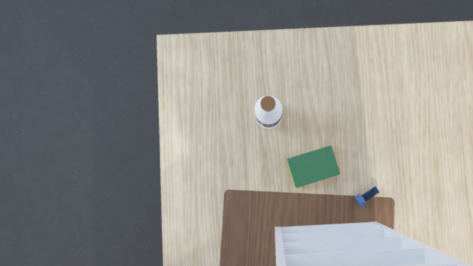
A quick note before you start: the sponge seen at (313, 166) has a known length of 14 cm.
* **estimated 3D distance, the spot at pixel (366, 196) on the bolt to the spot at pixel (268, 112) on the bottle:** 43.4 cm
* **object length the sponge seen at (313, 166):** 14 cm
